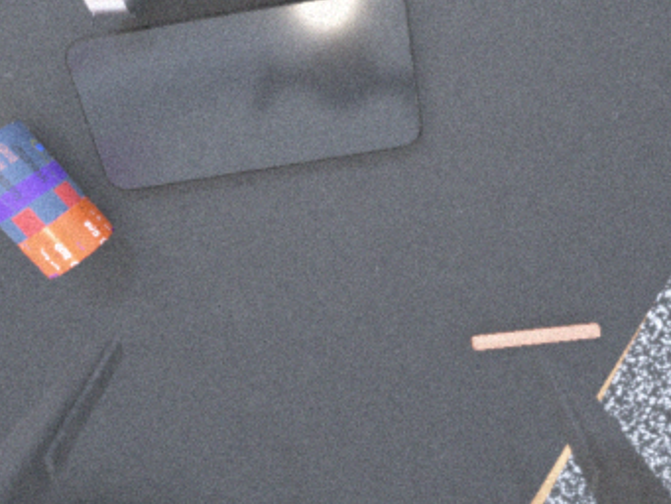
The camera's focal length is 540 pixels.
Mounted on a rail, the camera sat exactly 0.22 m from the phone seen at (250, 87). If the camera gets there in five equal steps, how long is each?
It works out to 0.044 m.
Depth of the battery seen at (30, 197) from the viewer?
It's 0.223 m away.
